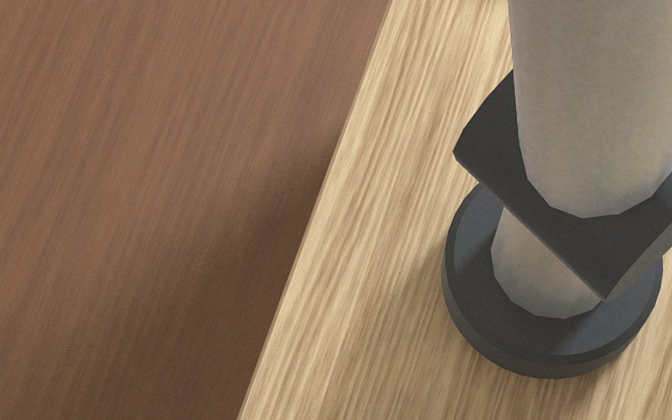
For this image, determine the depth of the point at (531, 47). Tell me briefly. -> I'd say 51.4 centimetres.
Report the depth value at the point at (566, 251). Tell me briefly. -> About 71.1 centimetres.
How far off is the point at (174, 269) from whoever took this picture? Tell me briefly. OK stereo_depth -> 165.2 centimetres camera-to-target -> Depth: 165.2 centimetres.
